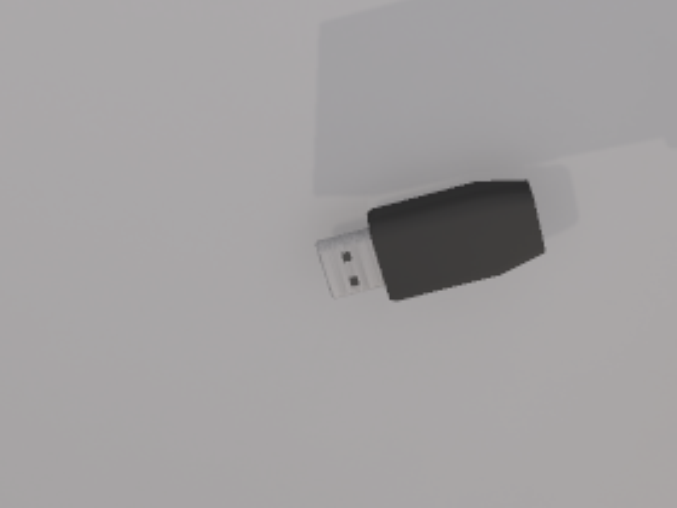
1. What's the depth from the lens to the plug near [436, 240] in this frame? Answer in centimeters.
14.9
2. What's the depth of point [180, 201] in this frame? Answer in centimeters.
15.2
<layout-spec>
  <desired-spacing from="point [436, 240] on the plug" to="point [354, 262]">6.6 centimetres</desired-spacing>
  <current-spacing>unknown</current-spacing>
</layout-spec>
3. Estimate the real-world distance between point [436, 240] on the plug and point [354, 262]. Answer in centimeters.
1.1
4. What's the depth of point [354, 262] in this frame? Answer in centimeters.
15.2
